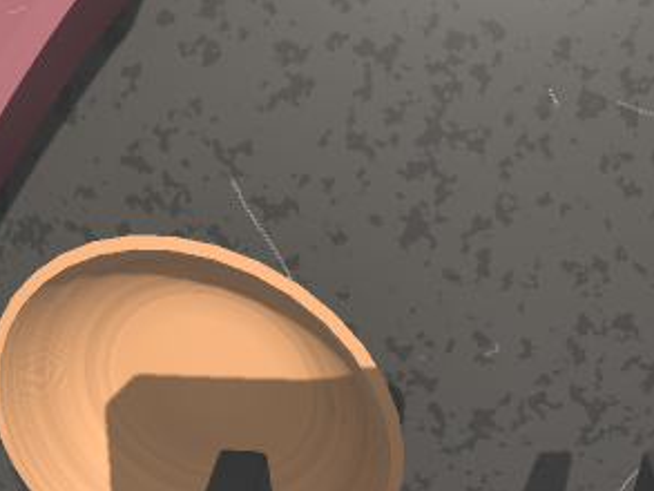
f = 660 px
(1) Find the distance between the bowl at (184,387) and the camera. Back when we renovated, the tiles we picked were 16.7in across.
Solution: 6.8in
